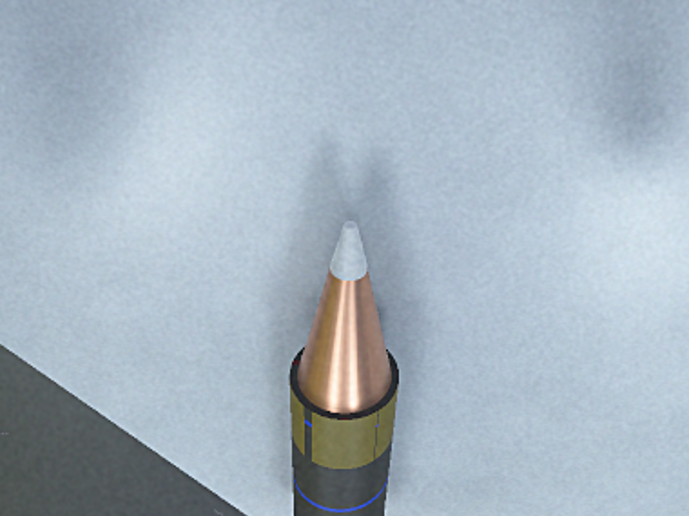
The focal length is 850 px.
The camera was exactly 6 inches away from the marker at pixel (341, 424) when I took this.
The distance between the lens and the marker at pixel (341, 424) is 6 inches.
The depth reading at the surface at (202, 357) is 7 inches.
